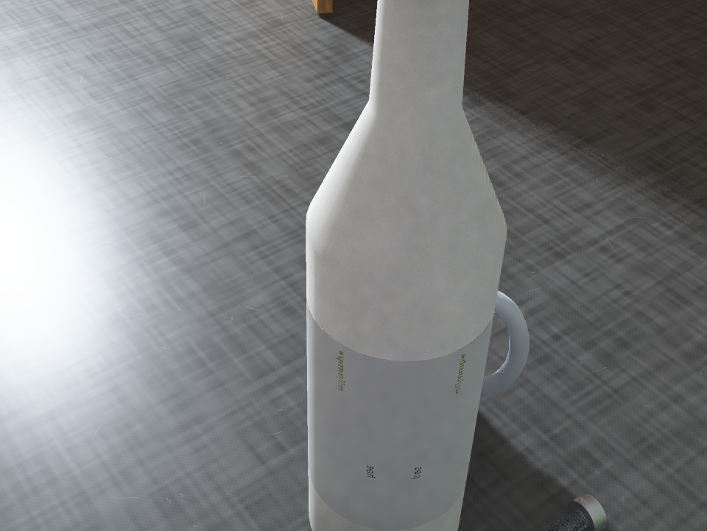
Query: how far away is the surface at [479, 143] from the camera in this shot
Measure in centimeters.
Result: 74 cm
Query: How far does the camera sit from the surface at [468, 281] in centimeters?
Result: 34.4 cm
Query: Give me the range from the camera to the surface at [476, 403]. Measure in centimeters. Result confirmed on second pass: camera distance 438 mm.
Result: 43.8 cm
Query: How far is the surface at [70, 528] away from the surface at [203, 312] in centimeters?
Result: 17.3 cm
